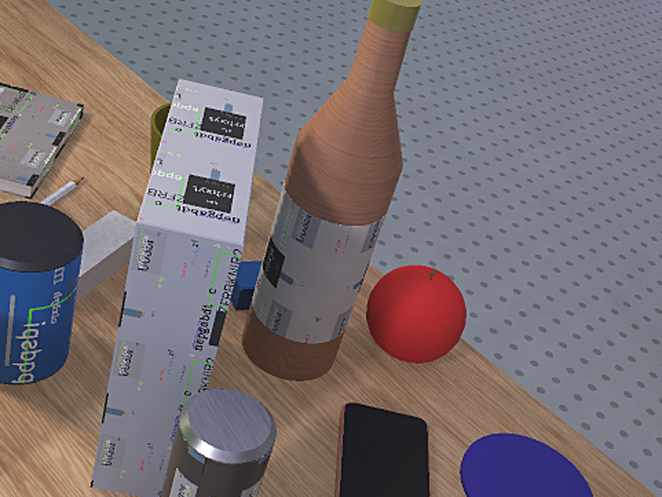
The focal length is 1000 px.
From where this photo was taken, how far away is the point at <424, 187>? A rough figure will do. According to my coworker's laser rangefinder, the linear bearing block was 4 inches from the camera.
105 inches

